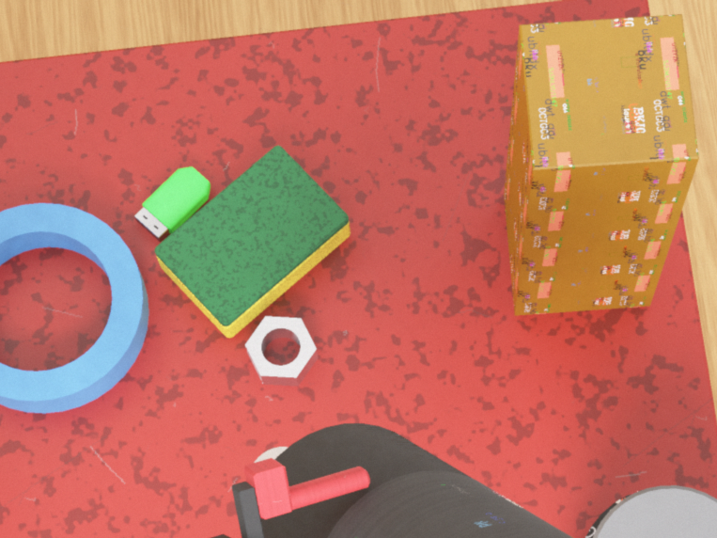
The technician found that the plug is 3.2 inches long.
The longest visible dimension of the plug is 3.2 inches.
